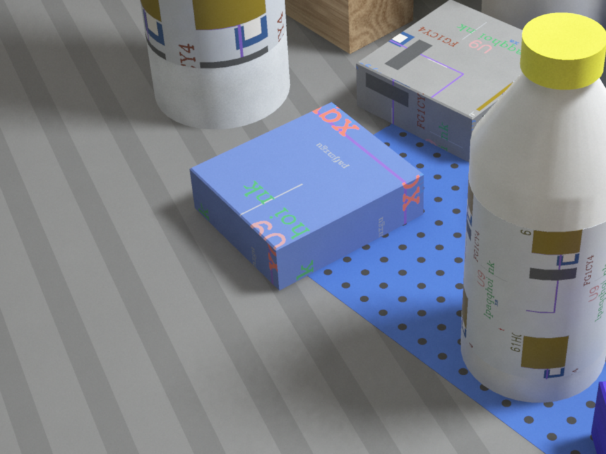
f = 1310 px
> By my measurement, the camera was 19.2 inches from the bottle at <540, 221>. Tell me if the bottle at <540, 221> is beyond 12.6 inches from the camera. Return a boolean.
True
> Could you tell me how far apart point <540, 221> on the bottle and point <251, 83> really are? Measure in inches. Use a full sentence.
From point <540, 221> on the bottle to point <251, 83> it is 9.7 inches.
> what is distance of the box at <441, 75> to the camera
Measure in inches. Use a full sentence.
The camera is separated from the box at <441, 75> by 26.9 inches.
